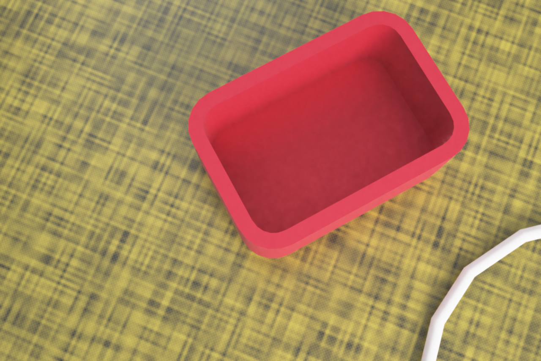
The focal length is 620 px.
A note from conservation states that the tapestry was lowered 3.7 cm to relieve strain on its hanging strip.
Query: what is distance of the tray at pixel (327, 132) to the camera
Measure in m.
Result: The camera sees the tray at pixel (327, 132) at a depth of 0.269 m.
